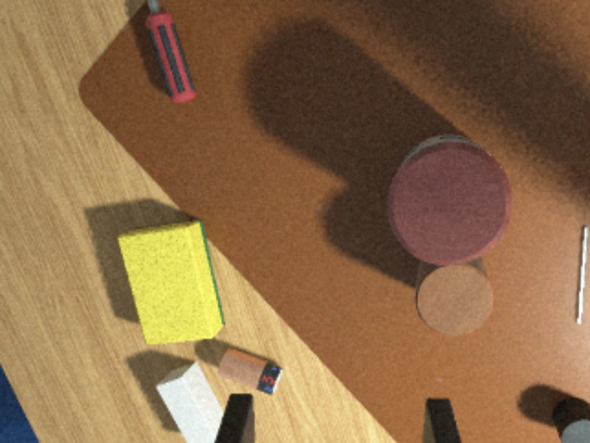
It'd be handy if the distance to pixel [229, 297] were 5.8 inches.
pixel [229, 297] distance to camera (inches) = 20.6
